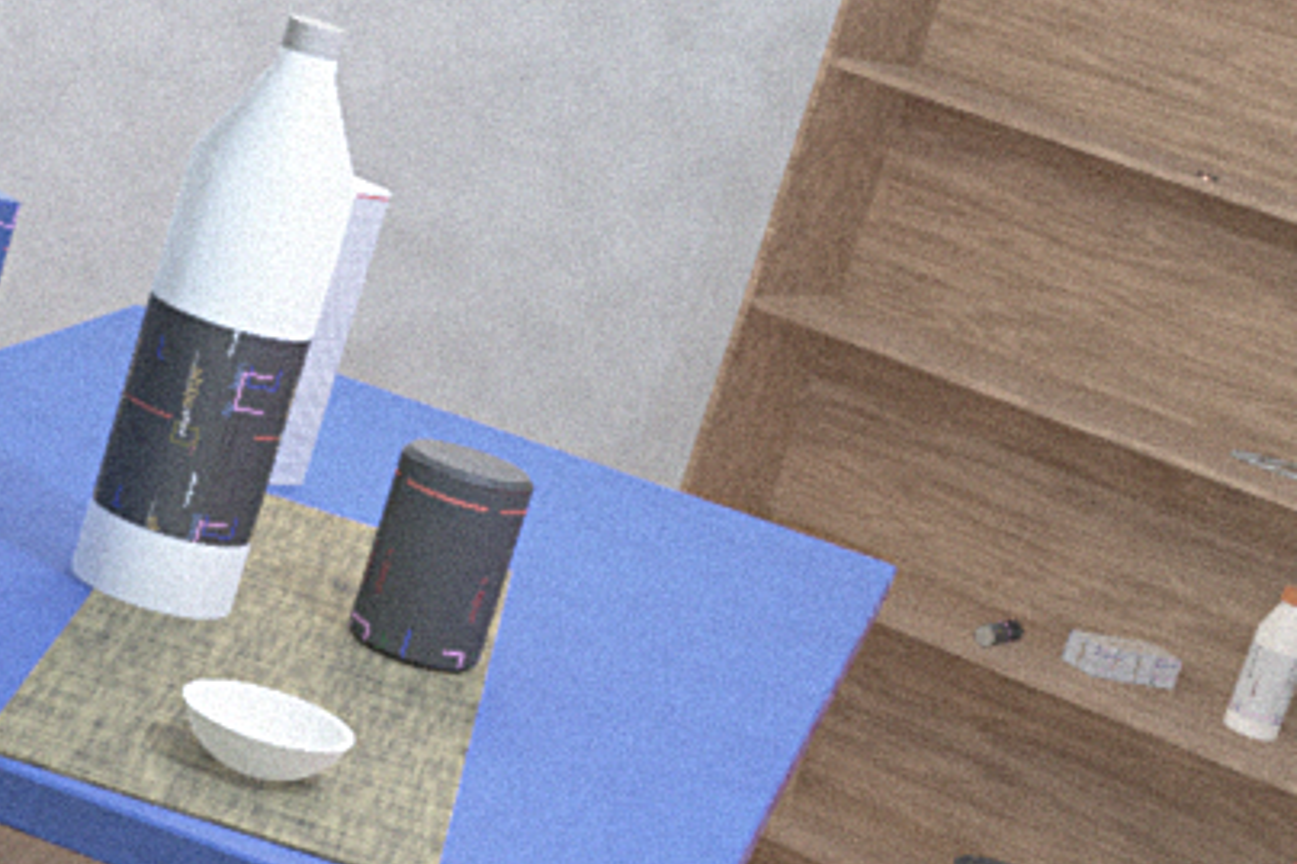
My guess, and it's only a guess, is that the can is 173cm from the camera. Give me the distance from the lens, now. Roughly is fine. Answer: about 187cm
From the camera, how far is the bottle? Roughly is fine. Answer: about 181cm
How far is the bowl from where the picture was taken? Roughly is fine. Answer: about 167cm
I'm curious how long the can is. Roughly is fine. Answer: about 12cm
